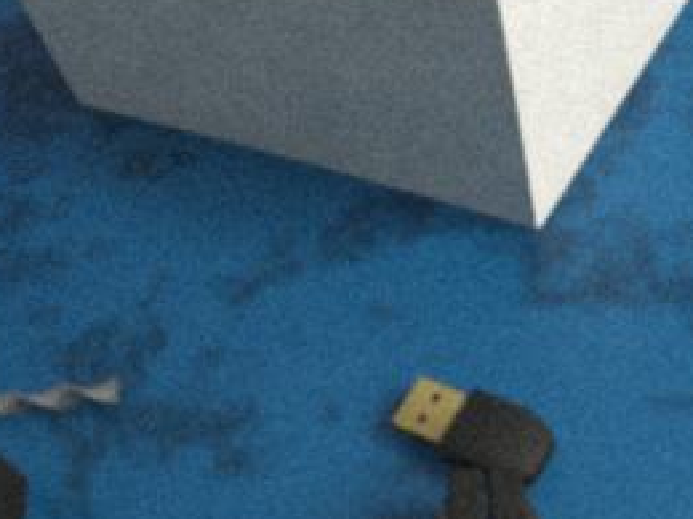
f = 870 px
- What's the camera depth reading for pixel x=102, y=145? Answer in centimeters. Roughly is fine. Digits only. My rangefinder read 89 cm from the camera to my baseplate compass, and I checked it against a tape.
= 28
